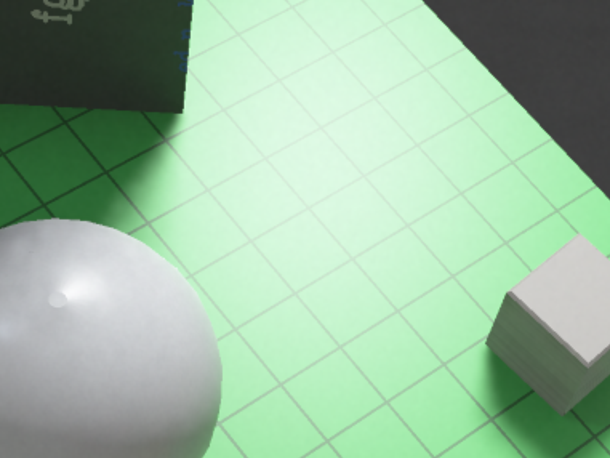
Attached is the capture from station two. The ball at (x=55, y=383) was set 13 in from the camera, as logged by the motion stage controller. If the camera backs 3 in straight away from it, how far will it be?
16 in
